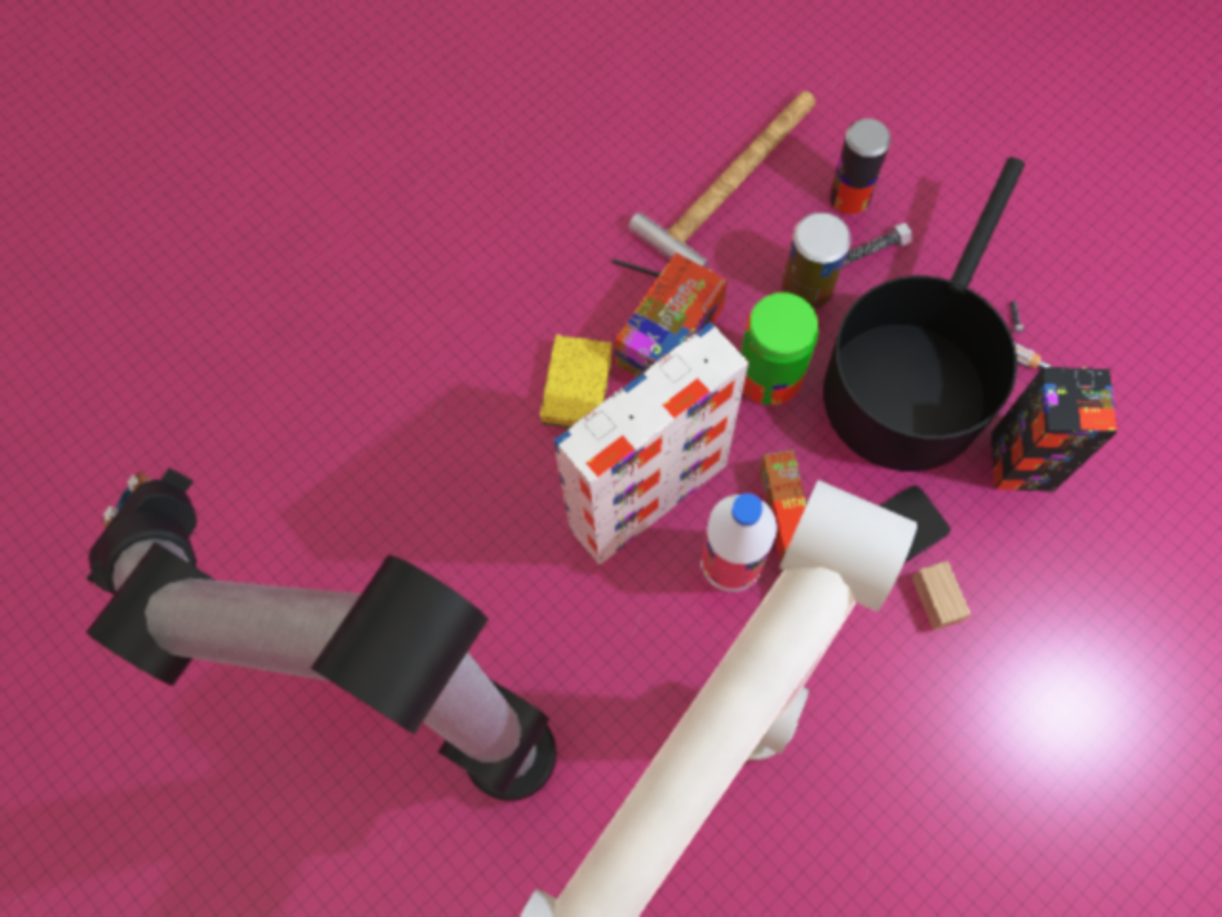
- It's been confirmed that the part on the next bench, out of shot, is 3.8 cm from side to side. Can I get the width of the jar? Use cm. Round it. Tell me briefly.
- My estimate is 8 cm.
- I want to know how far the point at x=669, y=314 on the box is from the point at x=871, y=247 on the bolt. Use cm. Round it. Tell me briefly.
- That's roughly 29 cm.
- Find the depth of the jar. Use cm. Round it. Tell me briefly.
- 124 cm or so.
